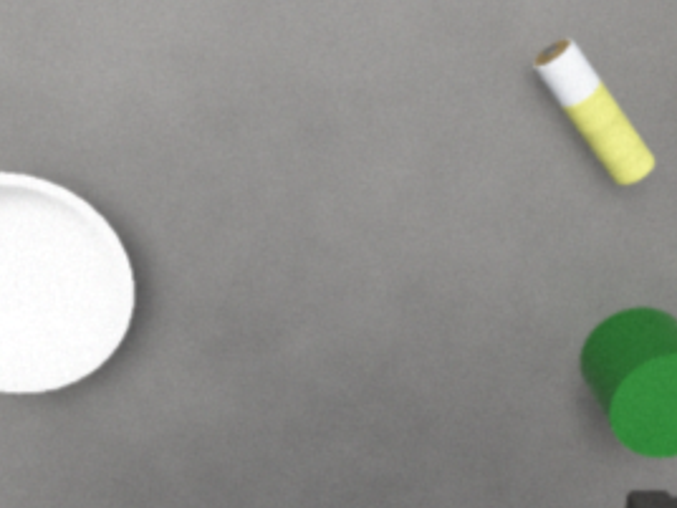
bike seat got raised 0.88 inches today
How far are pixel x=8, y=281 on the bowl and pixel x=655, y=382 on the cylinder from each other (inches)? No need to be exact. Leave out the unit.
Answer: 9
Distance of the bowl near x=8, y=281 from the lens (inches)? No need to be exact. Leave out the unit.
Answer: 12
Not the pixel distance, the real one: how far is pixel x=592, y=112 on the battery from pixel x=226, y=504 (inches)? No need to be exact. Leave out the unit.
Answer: 8
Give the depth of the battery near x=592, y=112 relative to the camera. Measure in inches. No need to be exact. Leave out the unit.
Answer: 11
